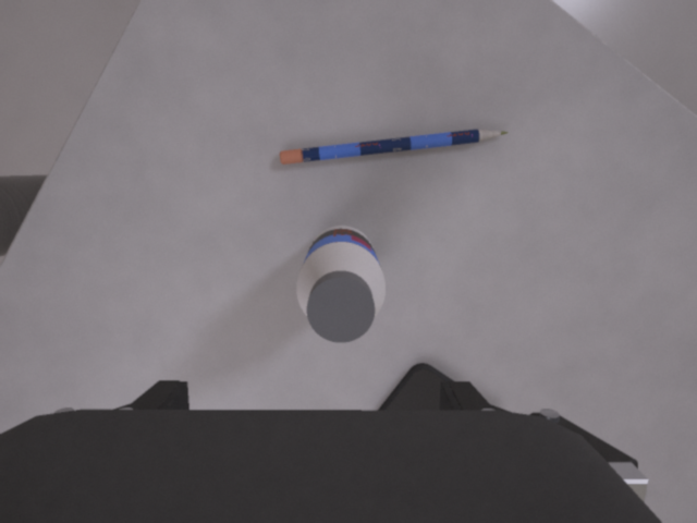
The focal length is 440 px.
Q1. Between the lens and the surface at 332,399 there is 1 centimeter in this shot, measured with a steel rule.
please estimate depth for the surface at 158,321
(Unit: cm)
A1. 31.1 centimeters

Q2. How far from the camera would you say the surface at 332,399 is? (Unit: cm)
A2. 1 centimeter can't be right. It looks like about 32.5 centimeters.

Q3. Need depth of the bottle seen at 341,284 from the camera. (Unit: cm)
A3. 19.1 centimeters

